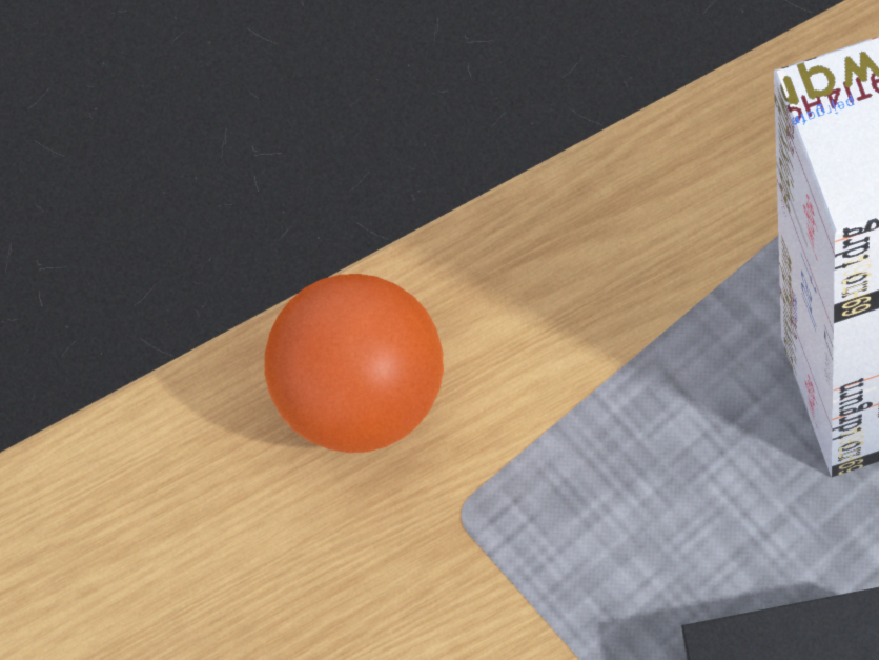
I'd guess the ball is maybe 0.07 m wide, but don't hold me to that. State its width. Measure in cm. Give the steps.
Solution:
Distance from the camera: about 134.3 cm
Edges: (264, 363), (443, 363)
Apparent size = 443 - 264 = 179 px
Focal length: about 3640 px
Actual size = distance from the camera * apparent size / focal length = 134.3 * 179 / 3640 = 6.6 cm
